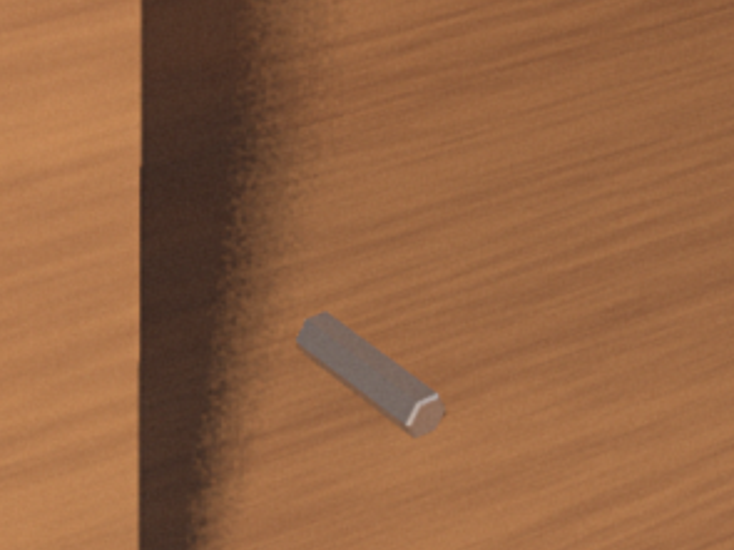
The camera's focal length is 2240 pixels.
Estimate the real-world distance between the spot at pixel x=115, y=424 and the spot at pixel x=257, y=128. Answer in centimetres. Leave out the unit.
24.1
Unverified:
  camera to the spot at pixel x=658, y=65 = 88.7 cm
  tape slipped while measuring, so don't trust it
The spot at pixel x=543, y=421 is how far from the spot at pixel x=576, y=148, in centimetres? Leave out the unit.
10.2
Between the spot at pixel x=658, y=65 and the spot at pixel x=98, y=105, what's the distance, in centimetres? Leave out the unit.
31.6
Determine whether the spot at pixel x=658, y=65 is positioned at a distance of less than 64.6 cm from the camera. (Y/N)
Y
